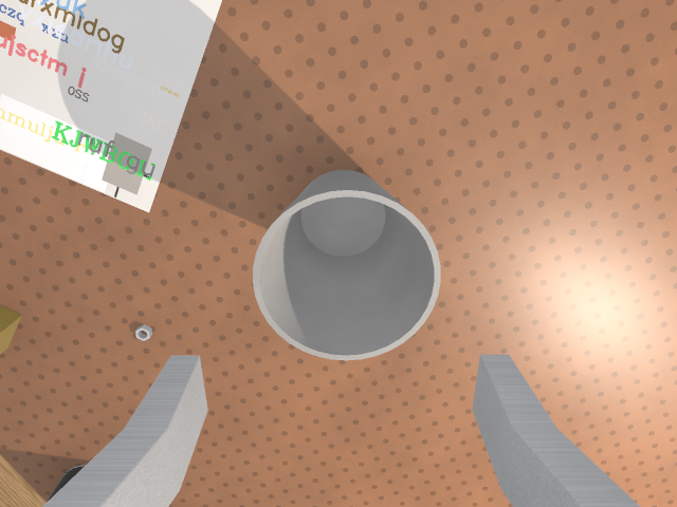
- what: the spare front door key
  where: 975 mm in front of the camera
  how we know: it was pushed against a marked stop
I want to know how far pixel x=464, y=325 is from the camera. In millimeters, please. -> 345 mm
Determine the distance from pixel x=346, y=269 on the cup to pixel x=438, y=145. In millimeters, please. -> 97 mm
